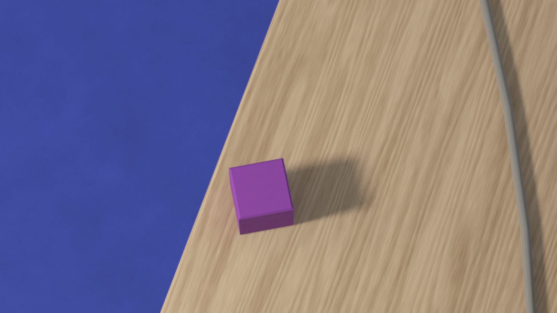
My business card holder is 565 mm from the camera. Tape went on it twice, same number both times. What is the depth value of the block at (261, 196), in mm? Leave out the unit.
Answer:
1170
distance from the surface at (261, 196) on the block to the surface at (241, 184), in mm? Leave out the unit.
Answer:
13
